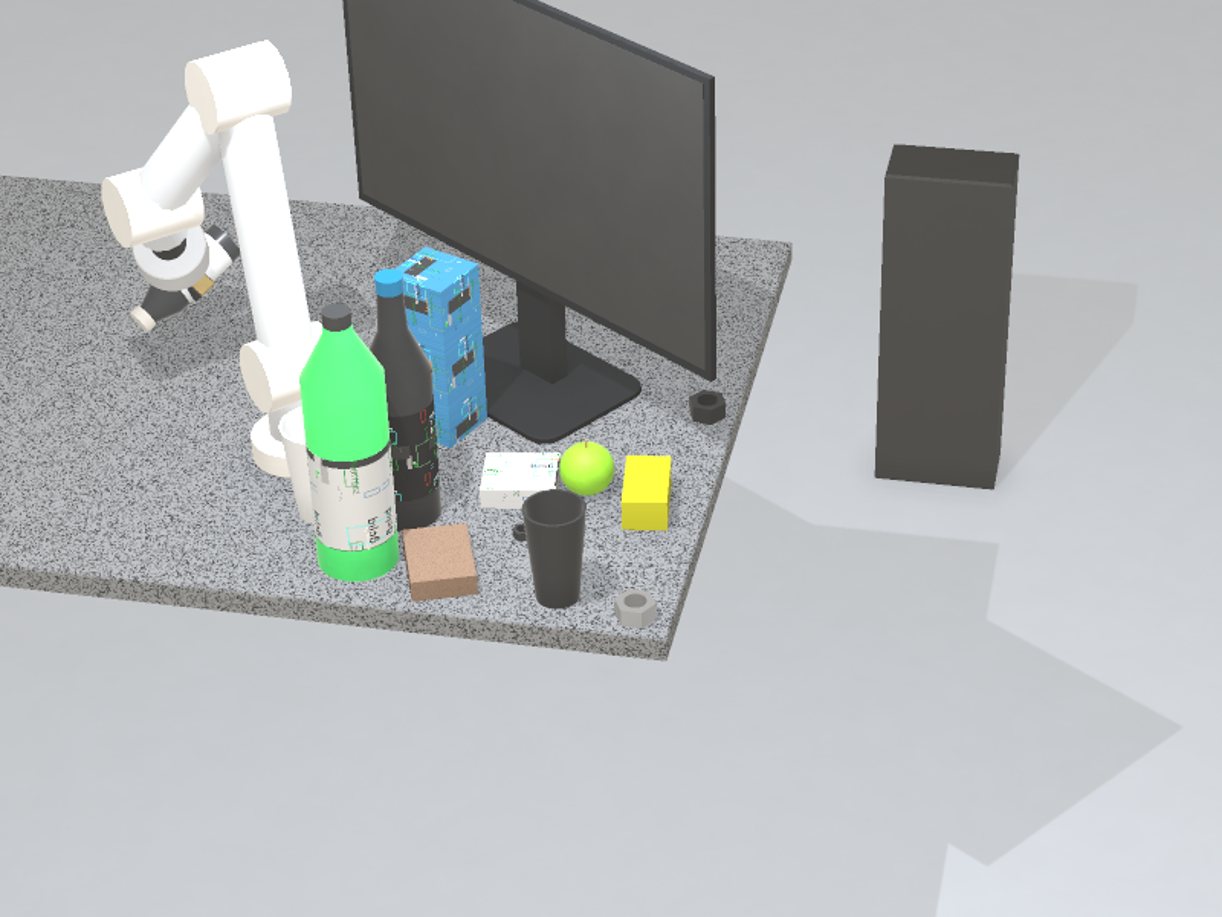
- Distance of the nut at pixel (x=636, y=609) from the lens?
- About 2.97 m.
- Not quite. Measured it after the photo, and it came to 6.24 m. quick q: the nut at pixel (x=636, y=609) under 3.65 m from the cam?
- No.
